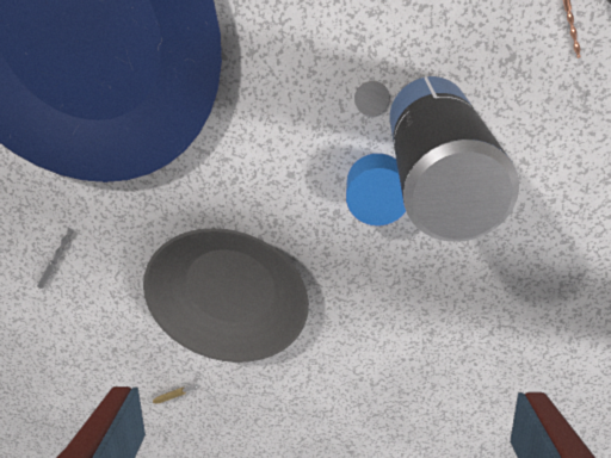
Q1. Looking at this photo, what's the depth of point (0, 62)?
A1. around 350 millimetres

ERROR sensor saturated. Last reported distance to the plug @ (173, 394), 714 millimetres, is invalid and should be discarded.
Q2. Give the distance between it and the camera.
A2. around 505 millimetres

